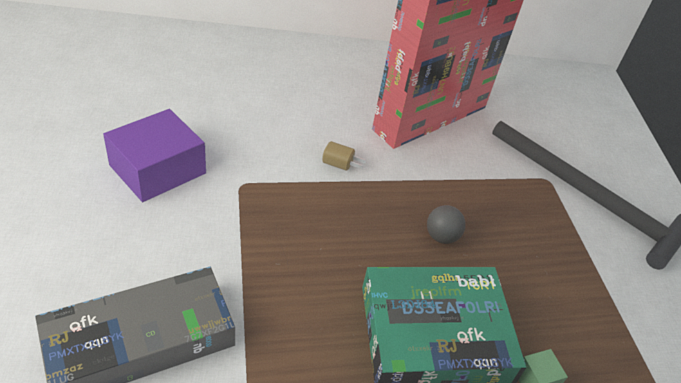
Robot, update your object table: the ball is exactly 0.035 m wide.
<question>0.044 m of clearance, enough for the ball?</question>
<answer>yes</answer>
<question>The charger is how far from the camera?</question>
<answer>0.634 m</answer>
